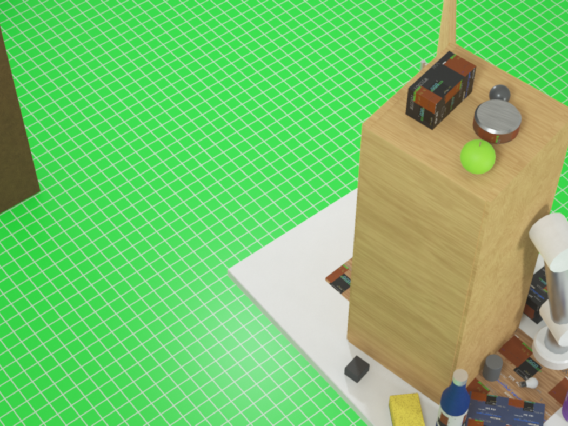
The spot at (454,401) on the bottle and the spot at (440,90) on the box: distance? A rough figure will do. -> 0.7 m.
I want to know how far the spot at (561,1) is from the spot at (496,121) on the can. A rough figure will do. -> 2.5 m.
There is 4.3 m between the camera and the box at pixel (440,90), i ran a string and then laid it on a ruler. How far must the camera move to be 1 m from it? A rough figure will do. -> 3.3 m.
